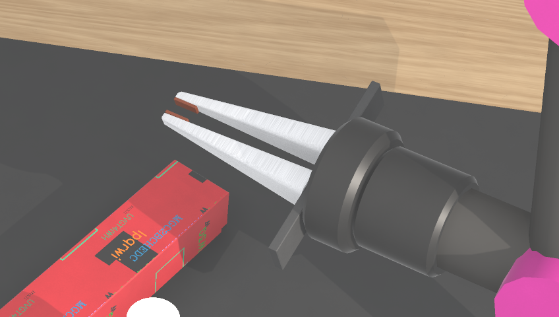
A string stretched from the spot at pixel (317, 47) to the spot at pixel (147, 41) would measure 24 cm.
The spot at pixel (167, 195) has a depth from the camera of 119 cm.
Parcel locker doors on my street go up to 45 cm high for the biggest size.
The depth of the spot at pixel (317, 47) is 249 cm.
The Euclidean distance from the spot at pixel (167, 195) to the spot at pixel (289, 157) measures 12 cm.
